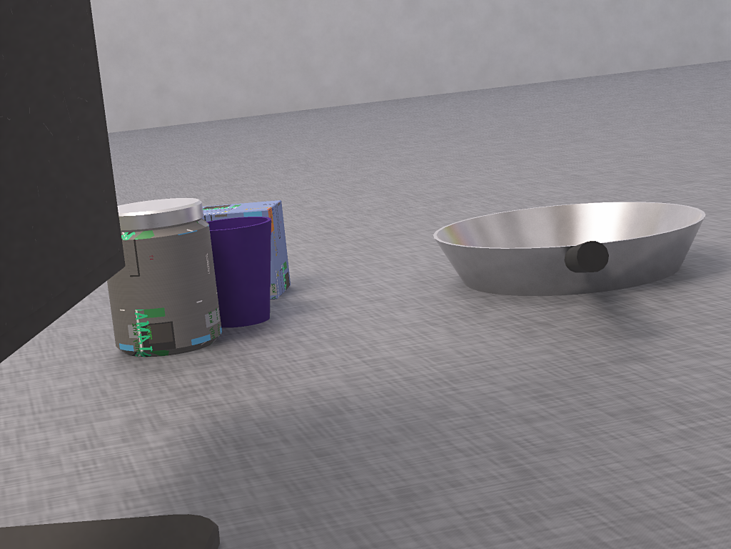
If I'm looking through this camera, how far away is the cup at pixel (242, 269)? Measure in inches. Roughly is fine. 45
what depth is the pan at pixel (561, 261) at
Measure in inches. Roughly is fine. 44
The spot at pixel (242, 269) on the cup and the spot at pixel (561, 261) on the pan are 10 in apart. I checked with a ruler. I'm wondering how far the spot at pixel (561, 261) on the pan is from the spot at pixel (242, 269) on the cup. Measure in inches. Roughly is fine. 10
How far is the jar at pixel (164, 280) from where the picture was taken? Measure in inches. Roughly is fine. 40
